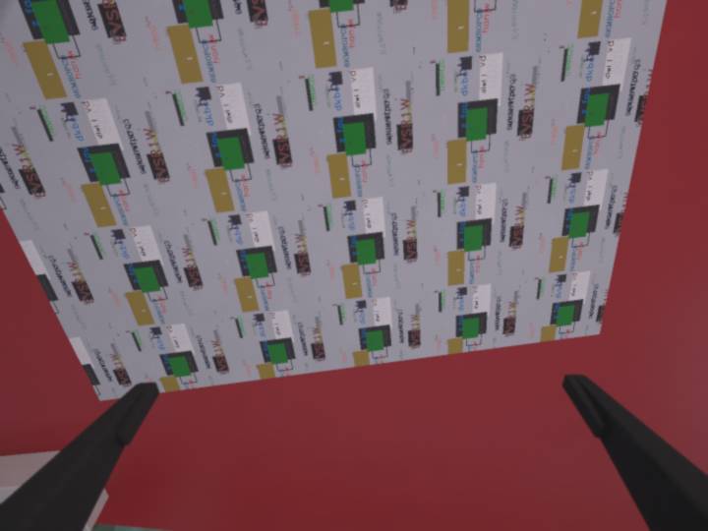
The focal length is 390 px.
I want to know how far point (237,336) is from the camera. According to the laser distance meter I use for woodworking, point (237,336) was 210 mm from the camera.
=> 210 mm.
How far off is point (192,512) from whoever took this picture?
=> 268 mm.
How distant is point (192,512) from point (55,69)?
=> 274 mm.
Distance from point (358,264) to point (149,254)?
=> 102 mm.
